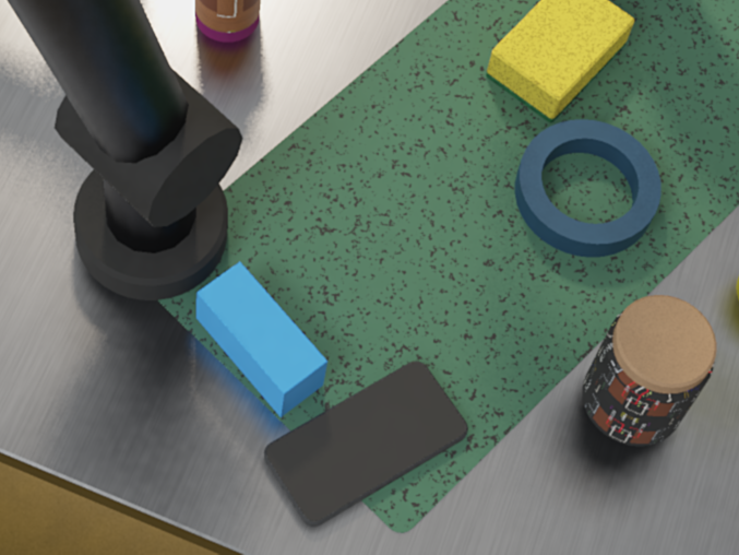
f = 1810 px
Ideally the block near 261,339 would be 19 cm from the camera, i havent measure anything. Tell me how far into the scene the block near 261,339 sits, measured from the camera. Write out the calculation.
Actual size ~ 5.4 cm
Endpoints: (233, 361), (286, 316)
Size in the image = sqrt((286 - 233)**2 + (361 - 316)**2) = 70 px
Depth = focal length * actual size / size in the image = 1810 * 5.4 / 70 = 139.6 cm
